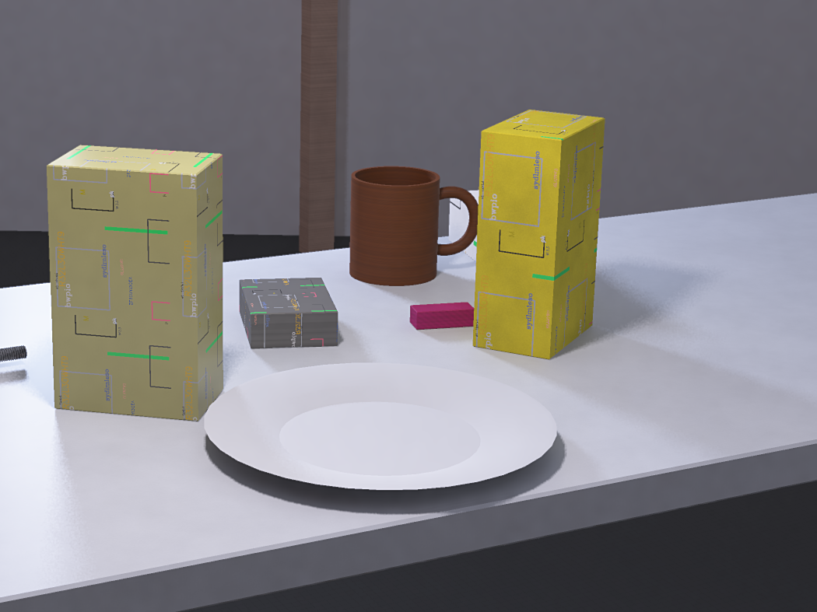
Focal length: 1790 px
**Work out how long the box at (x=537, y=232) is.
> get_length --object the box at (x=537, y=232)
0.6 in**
I think there's been a mix-up: it looks like 0.6 ft, not 0.6 in.

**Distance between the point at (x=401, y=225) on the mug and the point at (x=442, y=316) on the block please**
Approx. 0.4 ft

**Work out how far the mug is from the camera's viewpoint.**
Approx. 4.8 ft

